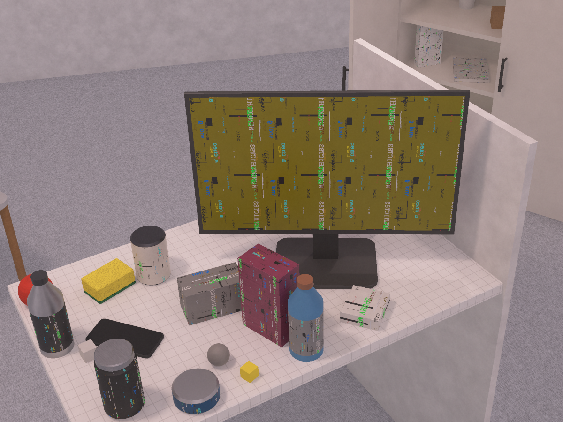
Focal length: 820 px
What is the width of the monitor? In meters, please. Approximately 0.54 metres
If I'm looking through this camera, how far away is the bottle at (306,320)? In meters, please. Approximately 1.48 metres
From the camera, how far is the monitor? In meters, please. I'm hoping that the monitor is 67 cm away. Approximately 1.64 metres
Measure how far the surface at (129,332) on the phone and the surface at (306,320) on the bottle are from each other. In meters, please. Approximately 0.37 metres
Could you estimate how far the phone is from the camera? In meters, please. Approximately 1.61 metres
